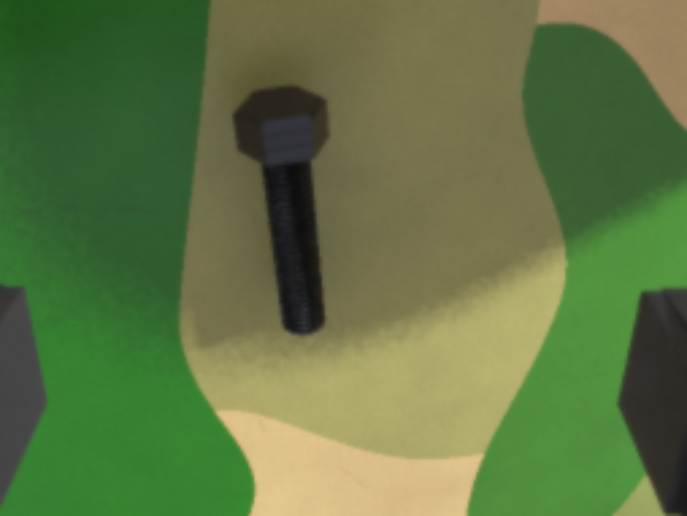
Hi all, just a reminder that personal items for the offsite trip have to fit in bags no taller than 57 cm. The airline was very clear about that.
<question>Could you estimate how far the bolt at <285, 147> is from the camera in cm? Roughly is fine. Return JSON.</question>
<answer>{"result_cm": 13}</answer>
